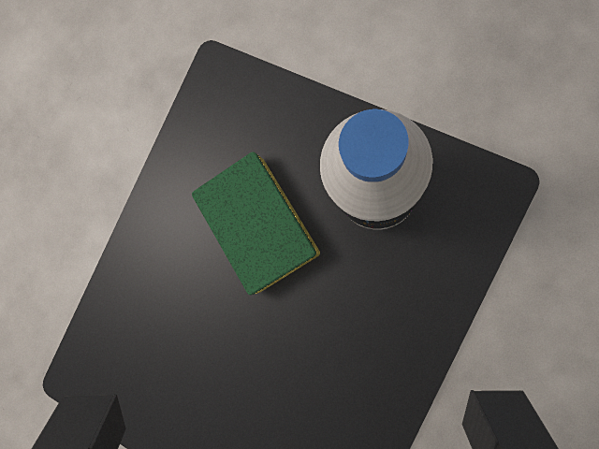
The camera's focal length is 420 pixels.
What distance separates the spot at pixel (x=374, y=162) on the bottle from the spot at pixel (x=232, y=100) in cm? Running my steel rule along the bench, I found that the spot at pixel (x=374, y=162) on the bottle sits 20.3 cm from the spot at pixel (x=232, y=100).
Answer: 20.3 cm
